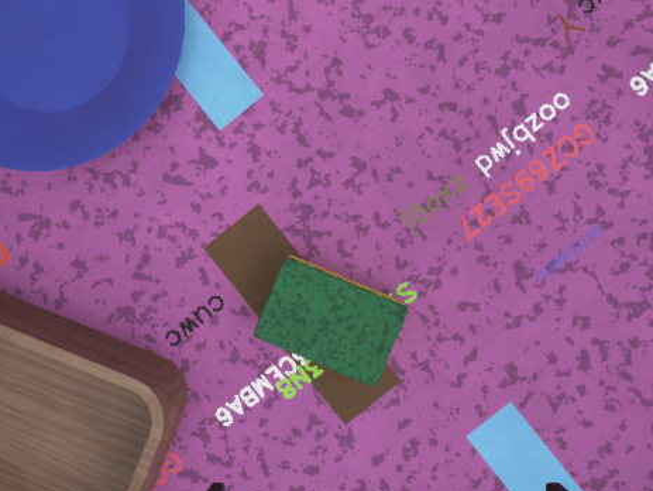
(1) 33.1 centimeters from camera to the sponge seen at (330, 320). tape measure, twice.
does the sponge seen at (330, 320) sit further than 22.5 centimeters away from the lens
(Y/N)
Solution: Y
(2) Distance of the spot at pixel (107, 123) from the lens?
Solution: 34.8 centimeters
